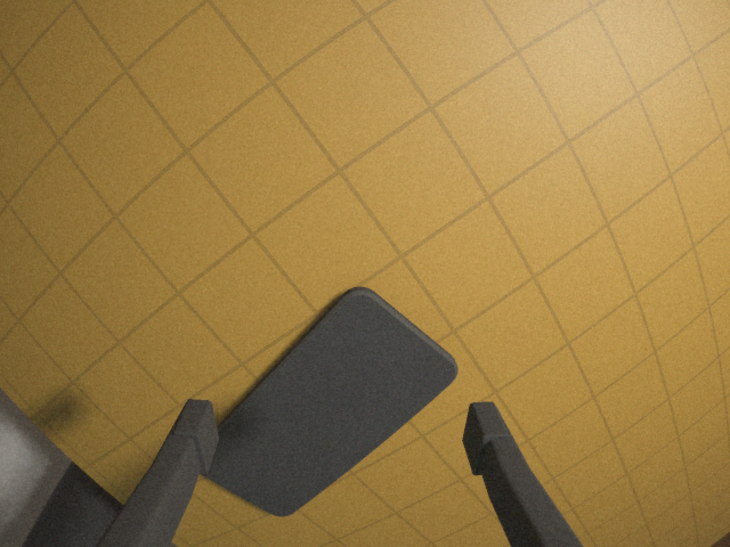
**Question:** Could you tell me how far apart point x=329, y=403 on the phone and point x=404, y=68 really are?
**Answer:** Around 16.9 centimetres

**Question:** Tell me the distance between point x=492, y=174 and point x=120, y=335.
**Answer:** Around 20.8 centimetres

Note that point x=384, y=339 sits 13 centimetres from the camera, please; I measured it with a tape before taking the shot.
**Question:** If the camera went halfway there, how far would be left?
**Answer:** 6.5 centimetres

